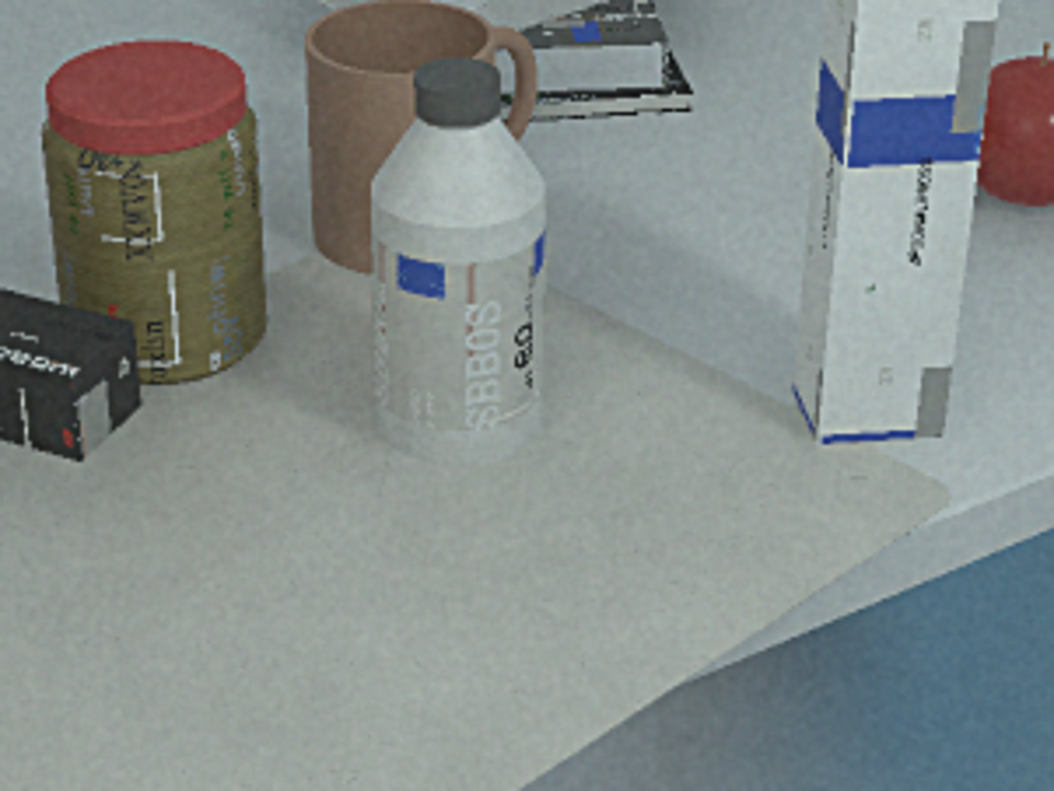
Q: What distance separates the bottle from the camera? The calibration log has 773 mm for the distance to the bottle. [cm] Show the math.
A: Depth ≈ 77.3 cm, as given
Answer: 77.3 cm
